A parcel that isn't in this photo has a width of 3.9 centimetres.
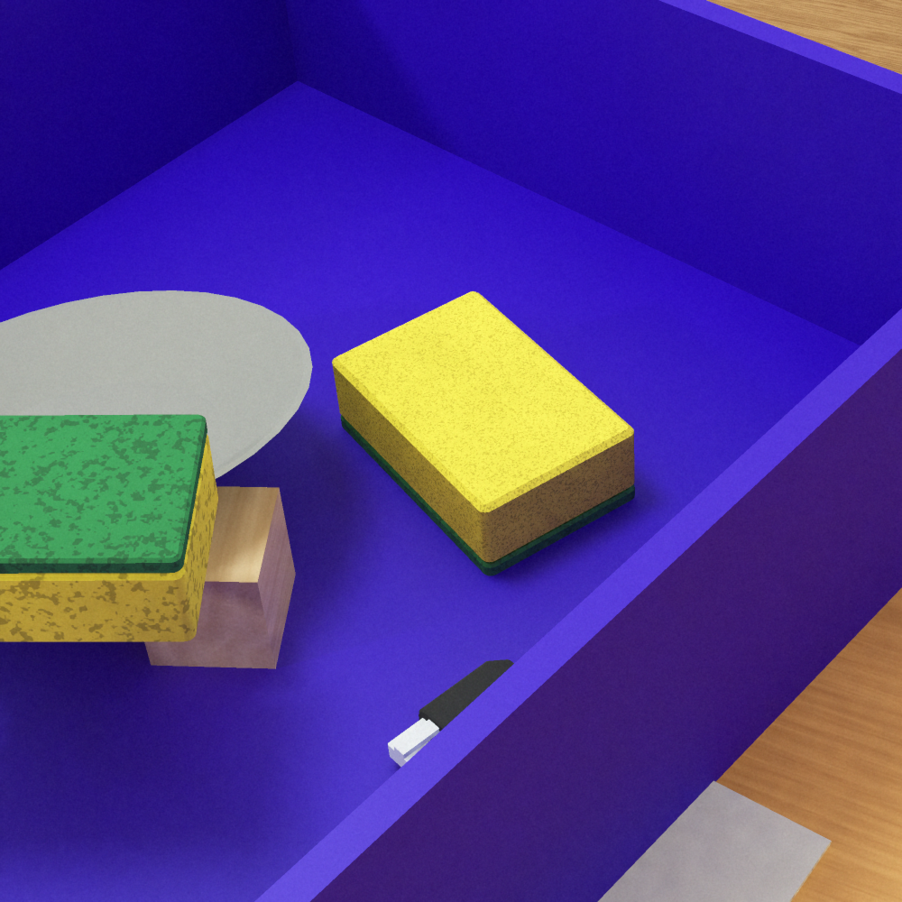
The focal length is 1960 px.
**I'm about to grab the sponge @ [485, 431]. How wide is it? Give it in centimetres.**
7.1 centimetres

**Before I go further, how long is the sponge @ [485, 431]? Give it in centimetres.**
10.4 centimetres

